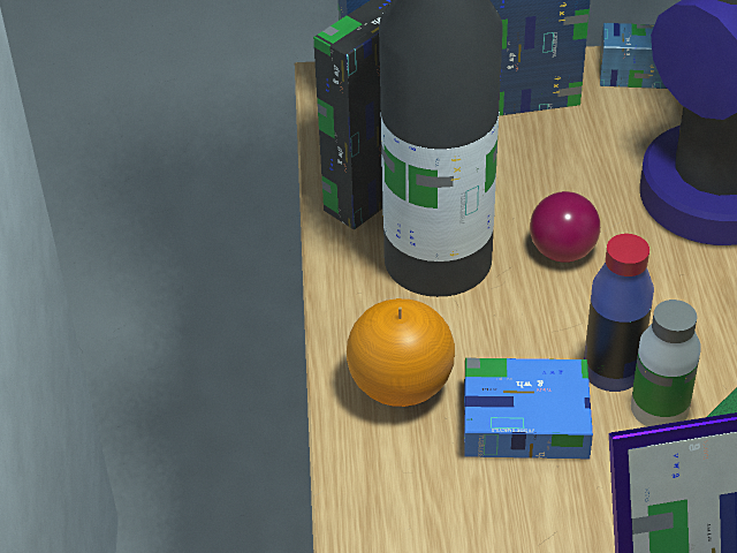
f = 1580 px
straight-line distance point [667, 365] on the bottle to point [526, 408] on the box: 11 cm
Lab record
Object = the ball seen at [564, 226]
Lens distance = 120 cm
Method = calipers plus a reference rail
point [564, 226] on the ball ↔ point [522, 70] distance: 19 cm
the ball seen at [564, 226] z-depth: 120 cm
